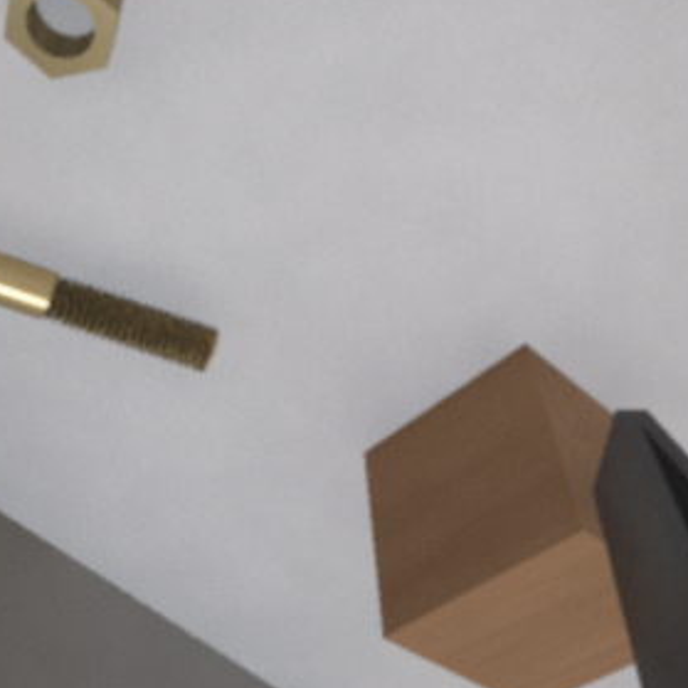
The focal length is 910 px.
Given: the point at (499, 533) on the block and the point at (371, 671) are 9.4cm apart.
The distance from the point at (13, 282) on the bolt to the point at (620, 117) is 7.7cm.
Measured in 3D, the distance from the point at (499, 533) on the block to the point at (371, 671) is 9.4cm.
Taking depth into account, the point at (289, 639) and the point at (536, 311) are 9.6cm apart.
